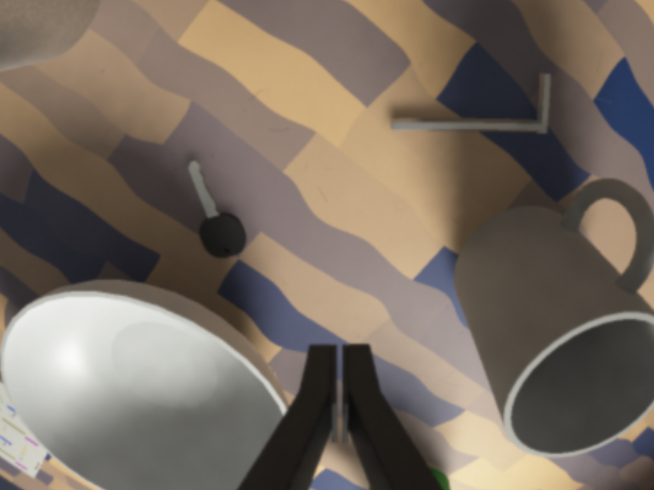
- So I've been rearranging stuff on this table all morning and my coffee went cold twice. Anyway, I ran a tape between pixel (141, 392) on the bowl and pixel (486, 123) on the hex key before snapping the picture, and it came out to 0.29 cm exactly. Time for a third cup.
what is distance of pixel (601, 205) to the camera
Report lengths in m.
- 0.243 m
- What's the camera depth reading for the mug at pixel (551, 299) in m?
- 0.172 m
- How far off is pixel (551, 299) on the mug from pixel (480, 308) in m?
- 0.046 m
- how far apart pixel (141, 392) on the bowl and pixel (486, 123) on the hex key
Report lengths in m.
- I think there's been a mix-up: it looks like 0.286 m, not 0.29 cm.
